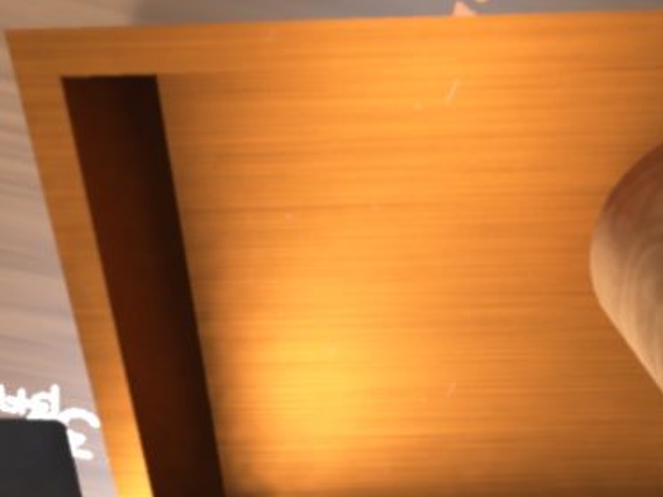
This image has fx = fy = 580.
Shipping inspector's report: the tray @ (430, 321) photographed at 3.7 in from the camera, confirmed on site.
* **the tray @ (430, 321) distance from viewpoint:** 3.7 in
